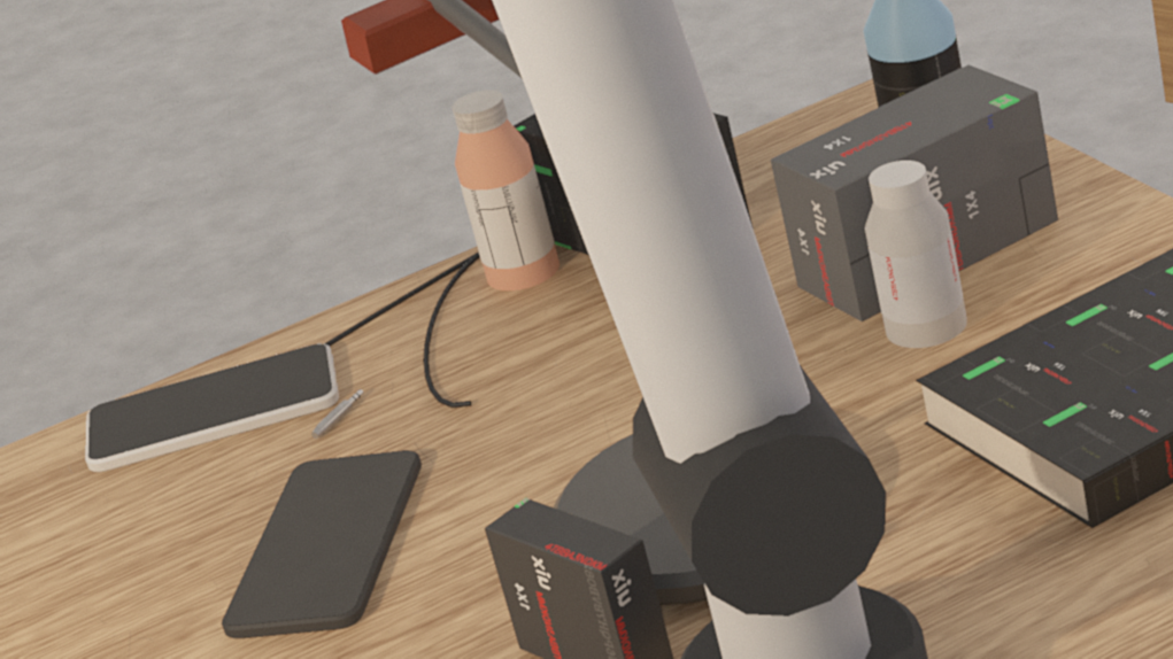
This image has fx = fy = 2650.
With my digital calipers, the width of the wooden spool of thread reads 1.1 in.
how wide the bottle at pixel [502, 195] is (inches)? 1.7
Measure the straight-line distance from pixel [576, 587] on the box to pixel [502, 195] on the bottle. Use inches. 16
